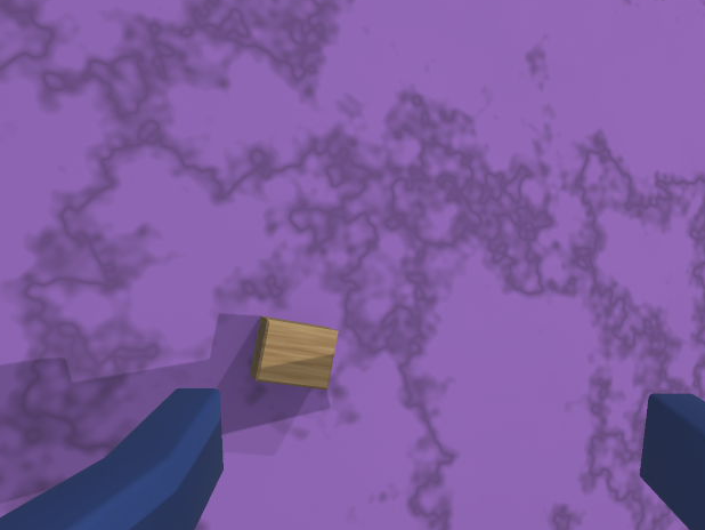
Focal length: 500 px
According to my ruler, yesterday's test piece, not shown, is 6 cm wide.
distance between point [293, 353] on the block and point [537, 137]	11 cm
